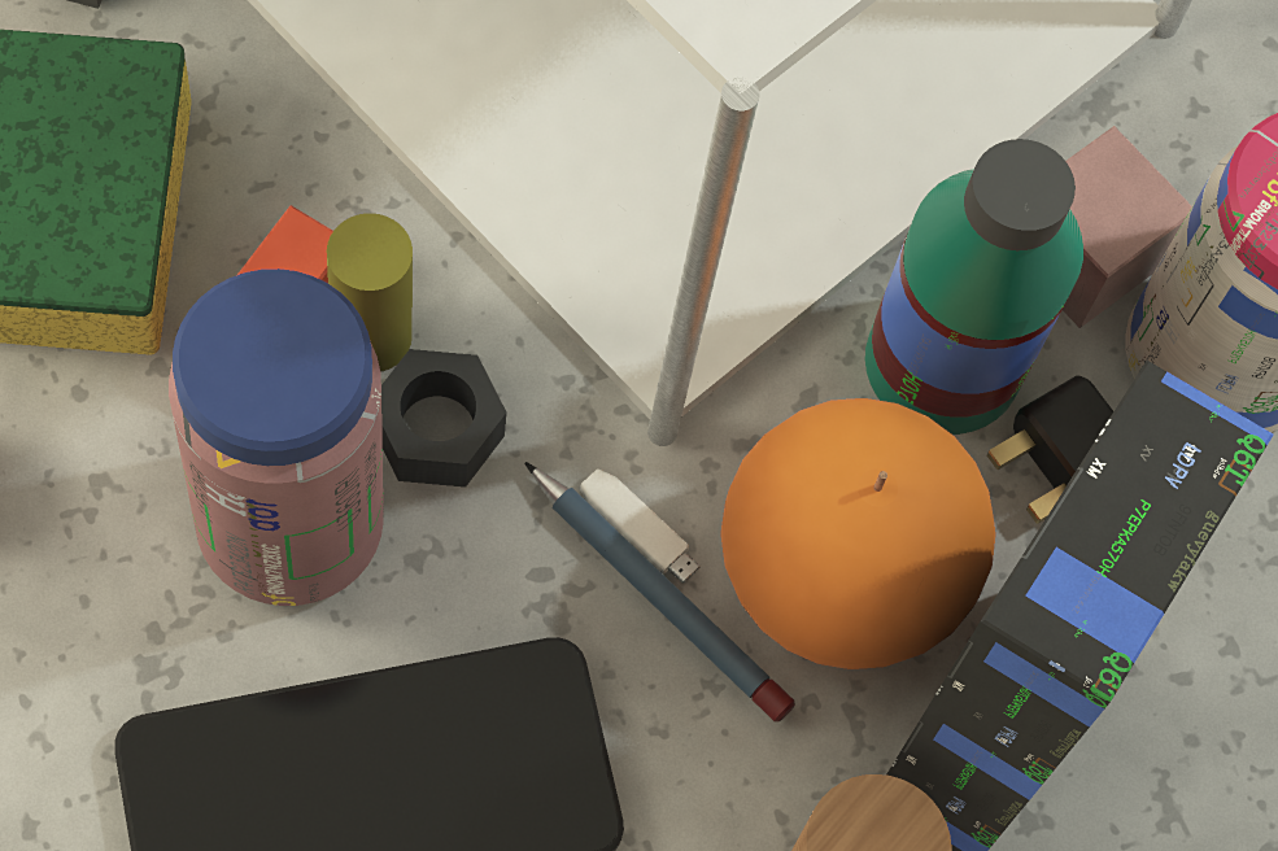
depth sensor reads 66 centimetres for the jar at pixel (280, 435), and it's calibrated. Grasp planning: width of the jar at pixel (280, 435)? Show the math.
Depth = 66.0 cm, as given
Edge pixels: (178, 439), (381, 435)
Span in pixels = √((381 - 178)² + (439 - 435)²) = 203 px
Focal length ≈ 2720 px
Physical span = depth · span in pixels / focal length = 66.0 · 203 / 2720 = 4.9 cm
